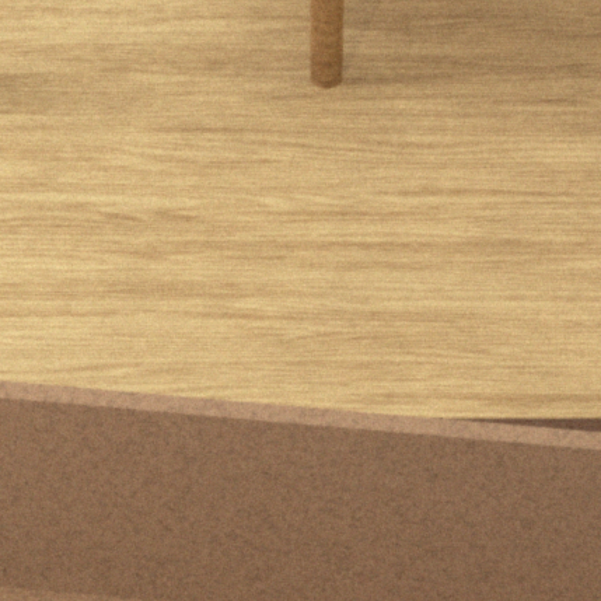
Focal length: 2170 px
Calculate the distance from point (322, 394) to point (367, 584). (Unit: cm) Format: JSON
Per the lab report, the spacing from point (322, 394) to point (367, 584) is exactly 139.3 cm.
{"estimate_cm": 139.3}

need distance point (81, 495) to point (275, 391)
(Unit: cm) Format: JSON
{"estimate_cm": 141.1}

